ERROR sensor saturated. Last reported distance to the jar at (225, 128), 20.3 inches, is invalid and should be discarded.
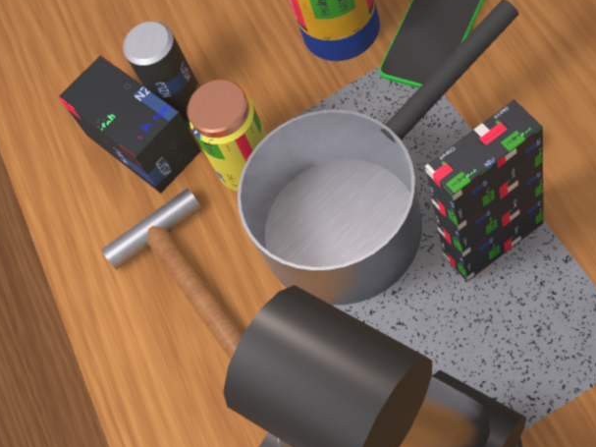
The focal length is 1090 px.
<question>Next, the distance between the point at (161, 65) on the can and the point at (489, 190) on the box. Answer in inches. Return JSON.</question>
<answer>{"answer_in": 14.5}</answer>
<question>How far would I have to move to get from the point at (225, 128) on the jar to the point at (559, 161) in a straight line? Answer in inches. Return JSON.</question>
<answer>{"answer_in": 13.3}</answer>
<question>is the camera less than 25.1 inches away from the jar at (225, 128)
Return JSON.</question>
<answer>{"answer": false}</answer>
